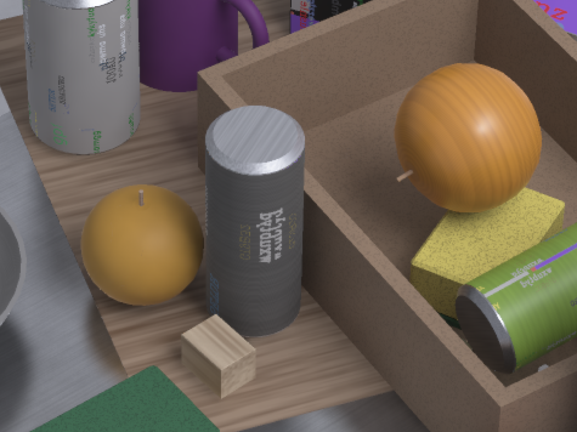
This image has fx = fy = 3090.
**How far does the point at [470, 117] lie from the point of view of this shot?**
around 1.67m

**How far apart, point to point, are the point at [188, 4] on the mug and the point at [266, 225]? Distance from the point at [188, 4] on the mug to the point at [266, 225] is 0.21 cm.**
Roughly 0.21m. The 0.21 cm figure must have the wrong number or unit.

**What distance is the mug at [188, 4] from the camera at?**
around 1.81m

